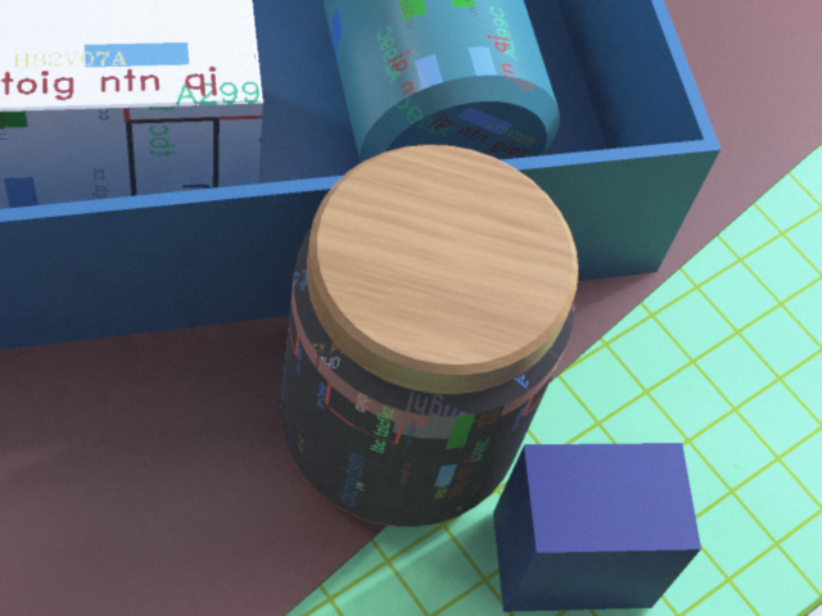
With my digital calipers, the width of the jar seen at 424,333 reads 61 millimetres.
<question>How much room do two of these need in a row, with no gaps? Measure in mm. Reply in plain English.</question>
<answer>That comes to 122 millimetres.</answer>
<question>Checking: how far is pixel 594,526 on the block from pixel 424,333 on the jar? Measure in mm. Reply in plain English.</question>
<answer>Measured in 3D, the distance from pixel 594,526 on the block to pixel 424,333 on the jar is 67 millimetres.</answer>
